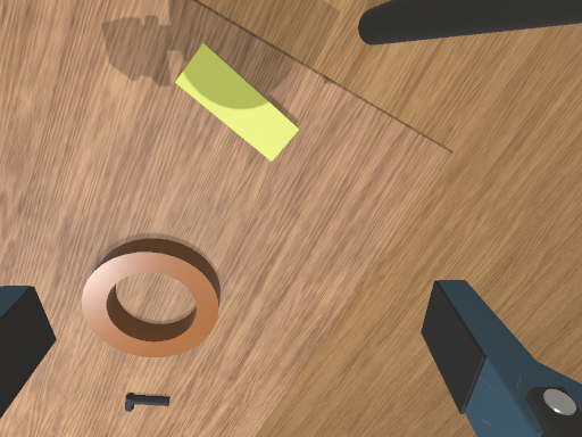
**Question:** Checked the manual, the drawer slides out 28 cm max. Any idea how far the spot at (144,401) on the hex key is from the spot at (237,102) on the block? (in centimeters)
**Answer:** 32.8 cm

